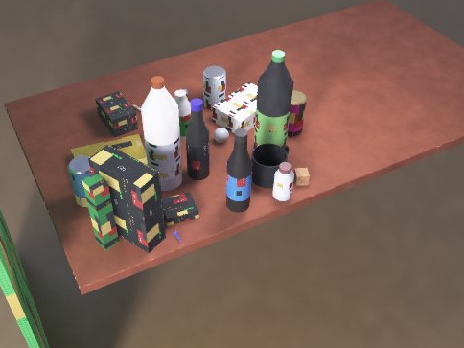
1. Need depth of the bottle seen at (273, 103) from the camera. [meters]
approximately 1.36 meters
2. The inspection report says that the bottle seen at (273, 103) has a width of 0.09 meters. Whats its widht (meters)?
0.09 meters
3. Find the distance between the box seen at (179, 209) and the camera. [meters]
approximately 1.46 meters
